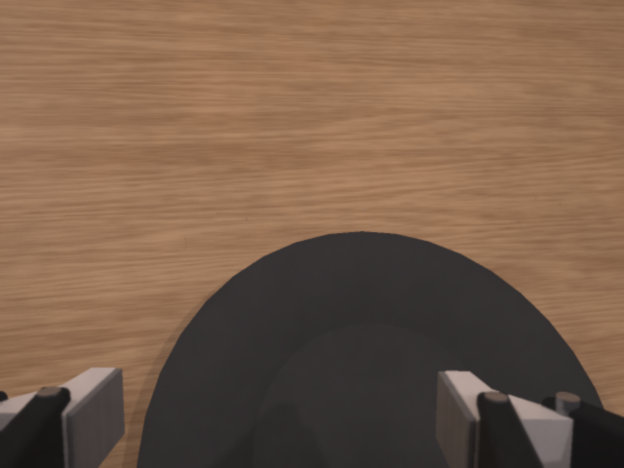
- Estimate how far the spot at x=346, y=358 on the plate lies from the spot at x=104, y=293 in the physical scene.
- 4.3 in
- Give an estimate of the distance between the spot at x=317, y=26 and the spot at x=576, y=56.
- 7.3 in
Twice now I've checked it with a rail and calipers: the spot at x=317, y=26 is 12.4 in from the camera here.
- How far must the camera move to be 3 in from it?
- 9.4 in
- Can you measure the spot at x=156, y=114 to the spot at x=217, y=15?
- 3.7 in
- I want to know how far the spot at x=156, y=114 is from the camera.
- 10.2 in
